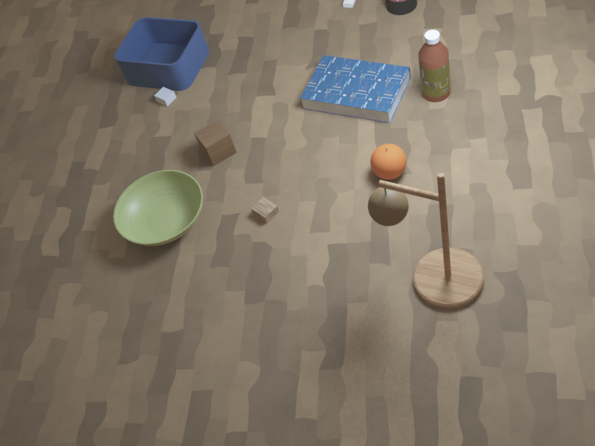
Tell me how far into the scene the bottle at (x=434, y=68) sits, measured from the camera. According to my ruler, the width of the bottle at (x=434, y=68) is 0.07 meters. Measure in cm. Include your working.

Actual size ~ 7.0 cm (given)
Opposite edges: (419, 67), (448, 65)
Apparent size = sqrt((448 - 419)**2 + (67 - 65)**2) = 29 px
Focal length ~ 780 px
Depth = focal length * actual size / apparent size = 780 * 7.0 / 29 = 188.3 cm
